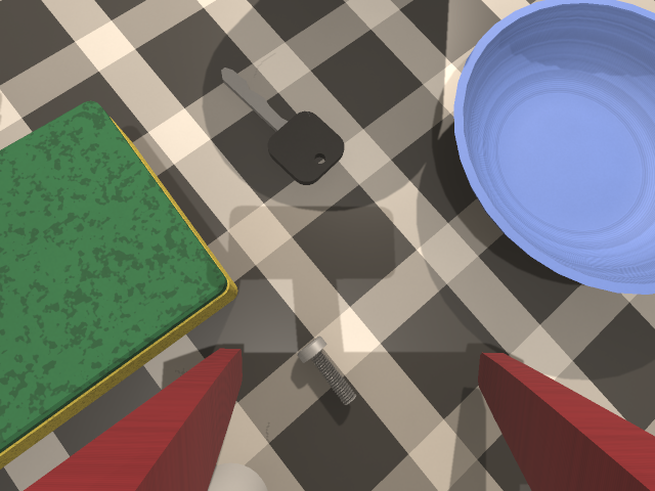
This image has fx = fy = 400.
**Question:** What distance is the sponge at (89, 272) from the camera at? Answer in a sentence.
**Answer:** In camera coordinates, the sponge at (89, 272) has a depth of 4.2 in.

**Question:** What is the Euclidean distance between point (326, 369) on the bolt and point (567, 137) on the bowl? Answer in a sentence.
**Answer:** Measured point to point, point (326, 369) on the bolt and point (567, 137) on the bowl are 4.8 in apart.

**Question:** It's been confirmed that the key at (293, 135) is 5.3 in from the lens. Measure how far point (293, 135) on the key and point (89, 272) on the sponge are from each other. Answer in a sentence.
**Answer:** Measured point to point, point (293, 135) on the key and point (89, 272) on the sponge are 2.9 in apart.

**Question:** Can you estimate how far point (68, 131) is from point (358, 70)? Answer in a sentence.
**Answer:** As the crow flies, point (358, 70) to point (68, 131) is 3.8 in.

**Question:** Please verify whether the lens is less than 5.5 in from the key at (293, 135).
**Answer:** yes

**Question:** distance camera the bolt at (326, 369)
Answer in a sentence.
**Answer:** Seen from the camera, the bolt at (326, 369) lies at a depth of 4.6 in.

